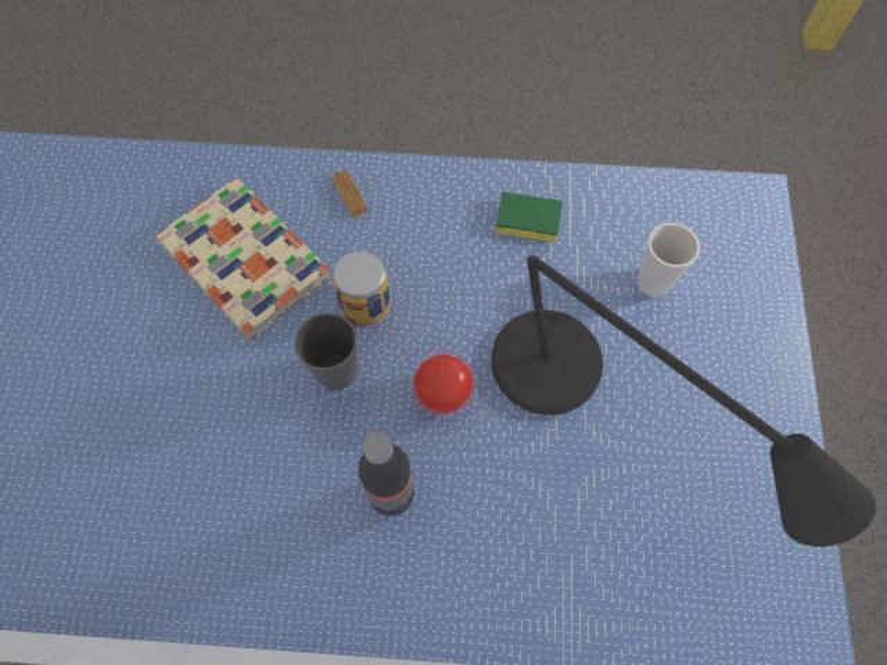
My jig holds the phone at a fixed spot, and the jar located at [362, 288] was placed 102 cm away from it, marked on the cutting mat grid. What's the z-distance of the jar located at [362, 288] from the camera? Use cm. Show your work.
Depth = 102.0 cm (your figure)
Answer: 102.0 cm
